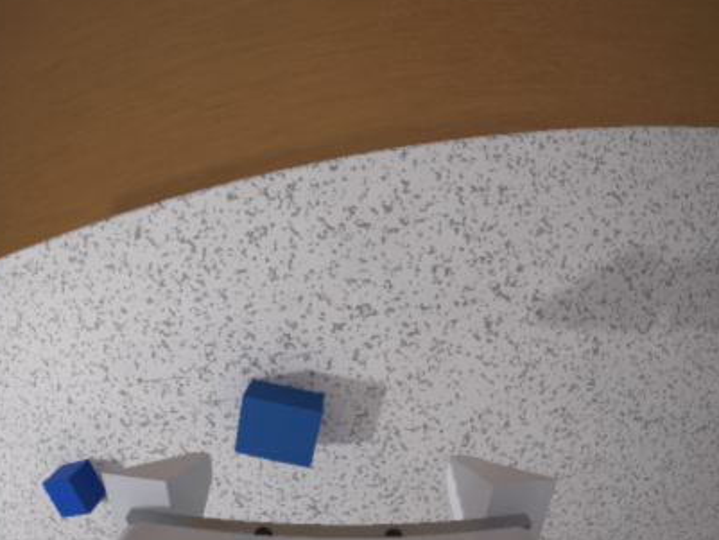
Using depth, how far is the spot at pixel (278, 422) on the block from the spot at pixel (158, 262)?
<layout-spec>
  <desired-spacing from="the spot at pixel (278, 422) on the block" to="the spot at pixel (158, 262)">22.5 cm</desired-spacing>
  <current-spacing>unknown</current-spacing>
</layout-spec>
12.4 cm.
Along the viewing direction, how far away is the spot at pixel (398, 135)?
109.9 cm.
